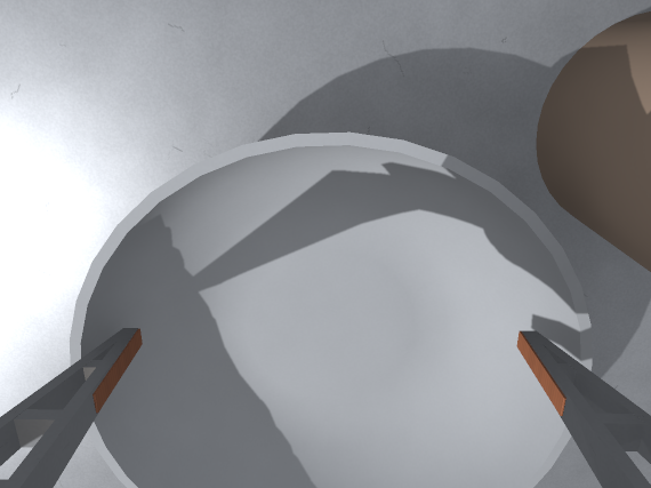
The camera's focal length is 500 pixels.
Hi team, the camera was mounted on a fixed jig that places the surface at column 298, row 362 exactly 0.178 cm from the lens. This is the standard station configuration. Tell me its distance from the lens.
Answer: Roughly 0.178 metres. The 0.178 cm figure must have the wrong number or unit.
